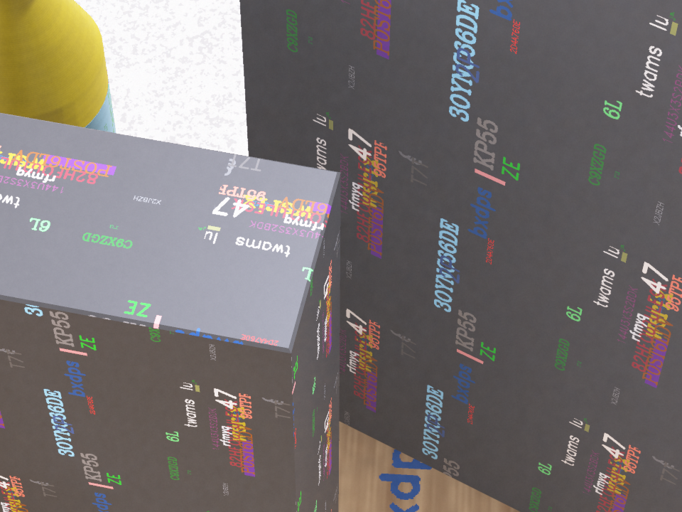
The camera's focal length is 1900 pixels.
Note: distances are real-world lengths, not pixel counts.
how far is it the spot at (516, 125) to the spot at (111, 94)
The 3D distance between the spot at (516, 125) and the spot at (111, 94) comes to 124 centimetres.
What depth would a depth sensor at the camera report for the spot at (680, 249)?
Seen from the camera, the spot at (680, 249) lies at a depth of 56.9 centimetres.
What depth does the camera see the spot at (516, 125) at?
The distance from the camera to the spot at (516, 125) is 56.6 centimetres.
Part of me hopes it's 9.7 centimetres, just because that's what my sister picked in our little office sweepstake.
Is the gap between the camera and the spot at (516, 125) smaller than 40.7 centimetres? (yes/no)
no
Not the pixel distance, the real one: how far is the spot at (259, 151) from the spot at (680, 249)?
The vector from the spot at (259, 151) to the spot at (680, 249) has a length of 15.6 centimetres.
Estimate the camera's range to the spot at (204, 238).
The z-distance from the camera to the spot at (204, 238) is 45.8 centimetres.
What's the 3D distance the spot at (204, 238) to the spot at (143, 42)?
The segment joining the spot at (204, 238) and the spot at (143, 42) has a length of 137.5 centimetres.
